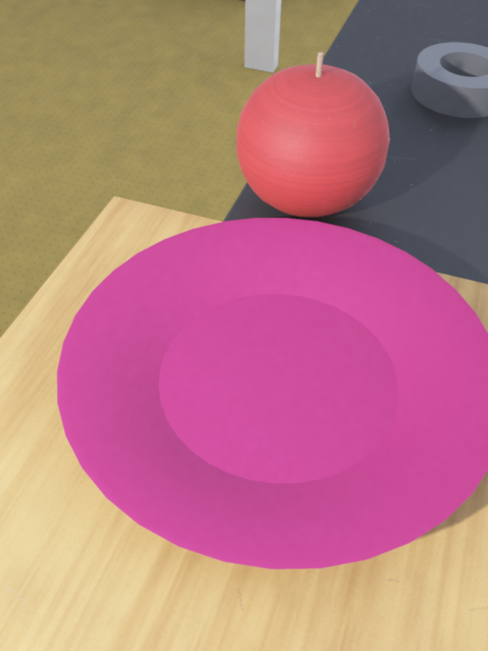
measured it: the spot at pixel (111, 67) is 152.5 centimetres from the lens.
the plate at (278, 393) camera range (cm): 21.9
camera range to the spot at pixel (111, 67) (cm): 152.5
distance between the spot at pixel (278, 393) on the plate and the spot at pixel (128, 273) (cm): 6.9
